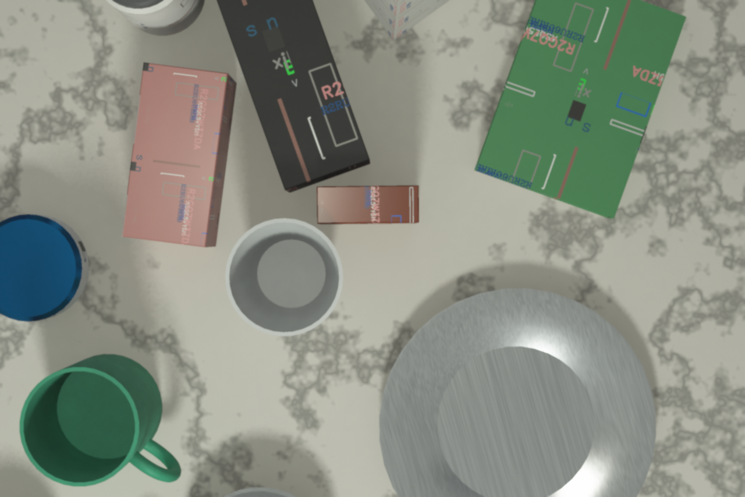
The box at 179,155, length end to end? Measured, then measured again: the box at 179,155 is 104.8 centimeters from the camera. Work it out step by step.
Distance from the camera ≈ 104.8 cm, as given
Opposite edges: (168, 242), (190, 68)
Span in the image = sqrt((190 - 168)^2 + (242 - 68)^2) = 175 px
Focal length ≈ 1420 px
Real span = distance from the camera * span in the image / focal length = 104.8 * 175 / 1420 = 12.9 cm
